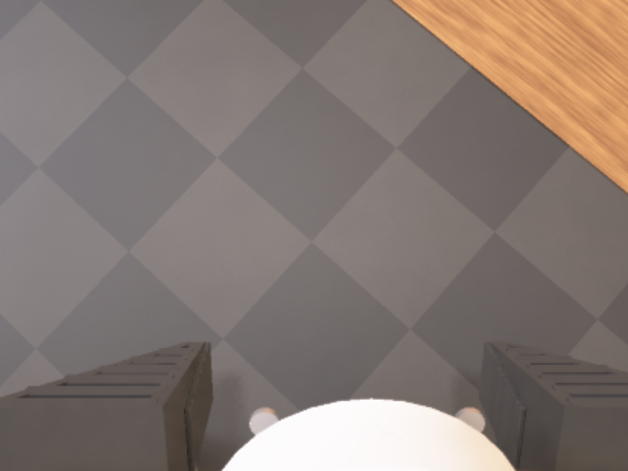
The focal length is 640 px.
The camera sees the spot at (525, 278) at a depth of 21.4cm.
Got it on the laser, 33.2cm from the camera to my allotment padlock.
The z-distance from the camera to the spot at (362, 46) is 22.7cm.
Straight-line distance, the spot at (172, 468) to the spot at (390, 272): 11.3cm.
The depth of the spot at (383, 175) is 22cm.
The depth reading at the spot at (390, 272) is 21.5cm.
